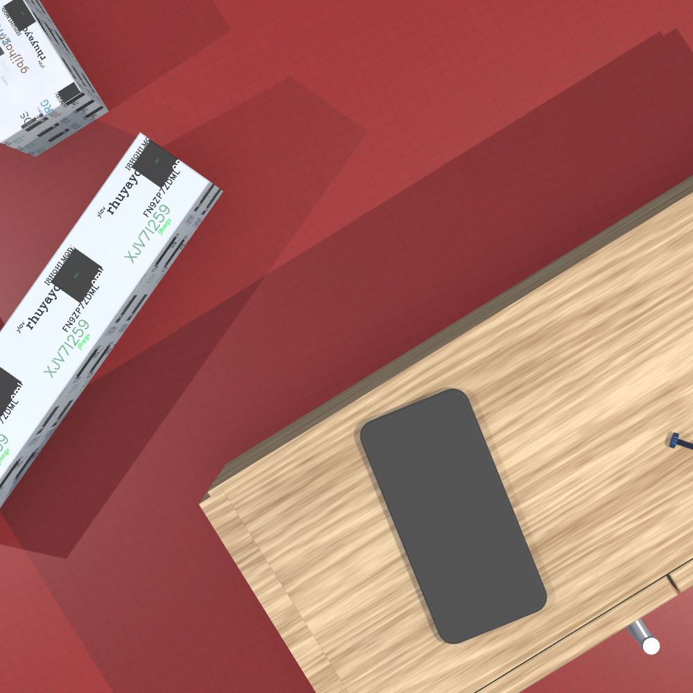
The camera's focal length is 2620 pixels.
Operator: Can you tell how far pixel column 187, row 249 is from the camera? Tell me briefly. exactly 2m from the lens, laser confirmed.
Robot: Pixel column 187, row 249 is at a depth of 2m.
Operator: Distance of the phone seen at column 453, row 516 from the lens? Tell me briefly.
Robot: The camera sees the phone seen at column 453, row 516 at a depth of 1.73m.
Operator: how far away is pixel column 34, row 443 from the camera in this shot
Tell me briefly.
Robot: Seen from the camera, pixel column 34, row 443 lies at a depth of 1.88m.
